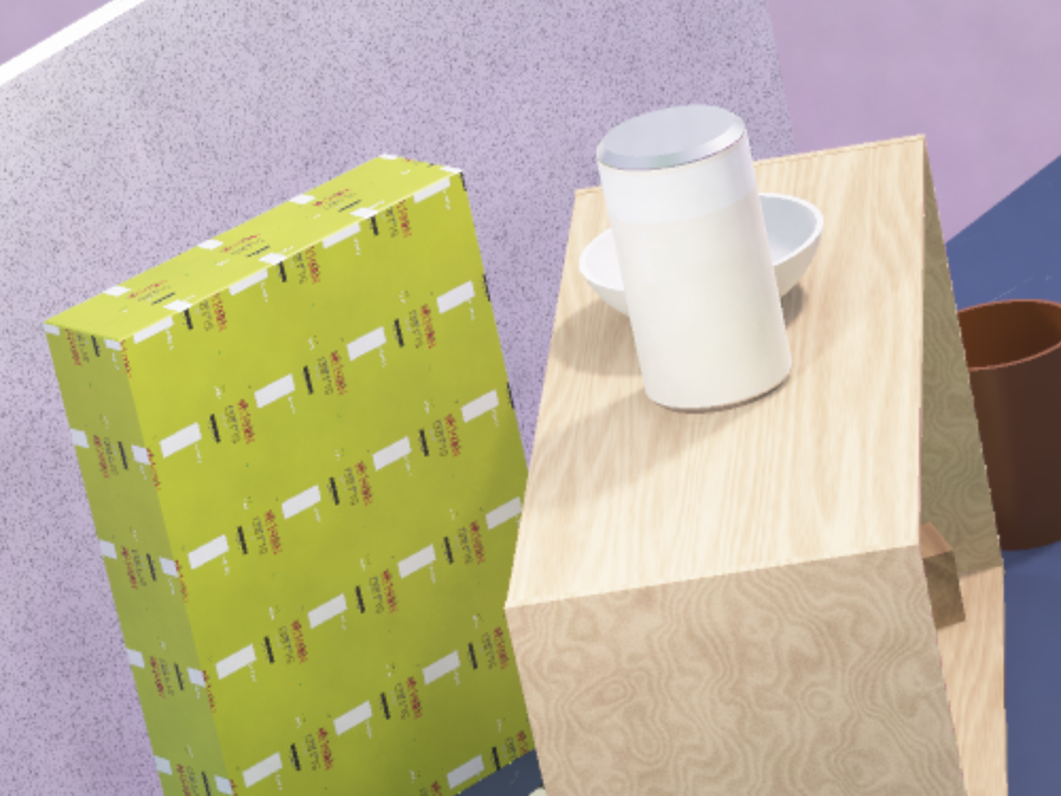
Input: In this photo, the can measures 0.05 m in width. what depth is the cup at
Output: 2.19 m
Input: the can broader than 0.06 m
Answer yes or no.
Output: no
